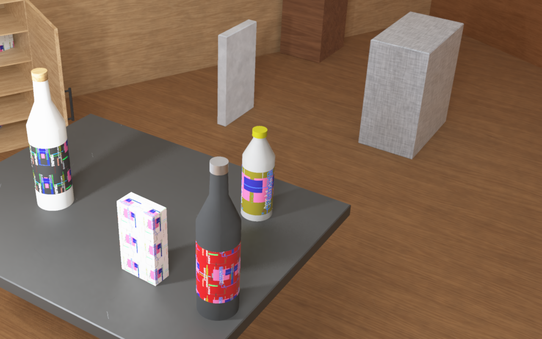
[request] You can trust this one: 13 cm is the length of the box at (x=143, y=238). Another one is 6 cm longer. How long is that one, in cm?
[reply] 19 cm
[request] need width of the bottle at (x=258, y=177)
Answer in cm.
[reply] 5 cm
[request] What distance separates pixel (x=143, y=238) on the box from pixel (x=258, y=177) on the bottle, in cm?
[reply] 23 cm
